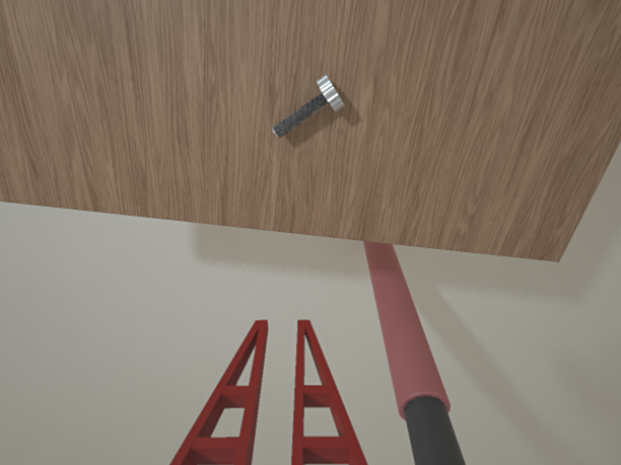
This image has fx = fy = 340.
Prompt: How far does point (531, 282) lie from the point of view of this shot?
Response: Estimated at 50in.

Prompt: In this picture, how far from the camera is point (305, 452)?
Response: Estimated at 3in.

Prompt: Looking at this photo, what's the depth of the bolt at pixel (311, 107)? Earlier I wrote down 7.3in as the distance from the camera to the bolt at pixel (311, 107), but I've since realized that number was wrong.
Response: Roughly 14.7in.

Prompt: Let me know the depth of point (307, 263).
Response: Roughly 50in.

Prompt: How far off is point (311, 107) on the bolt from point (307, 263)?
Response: Looks like 36.7in.

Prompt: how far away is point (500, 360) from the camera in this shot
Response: The depth is 57.3in.

